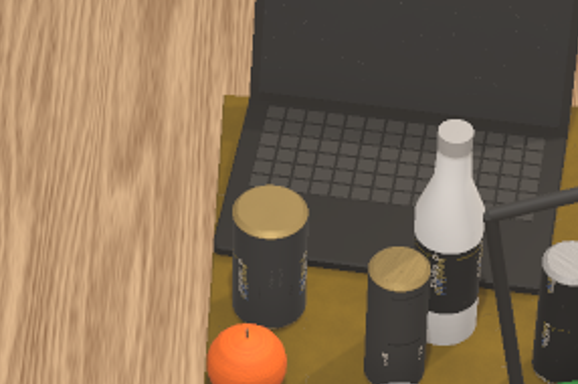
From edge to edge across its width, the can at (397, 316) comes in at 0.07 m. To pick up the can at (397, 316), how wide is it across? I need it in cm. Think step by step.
Actual size = 7.0 cm, as given
Answer: 7.0 cm
